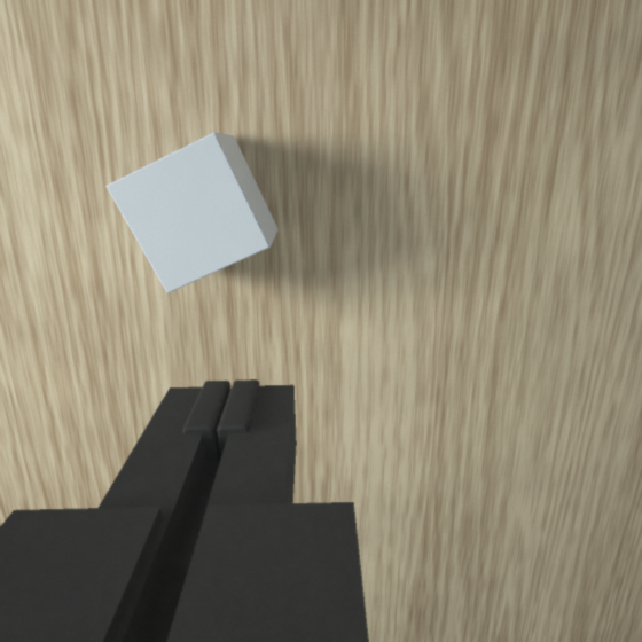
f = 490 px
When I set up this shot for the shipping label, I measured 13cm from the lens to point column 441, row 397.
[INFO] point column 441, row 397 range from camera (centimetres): 13
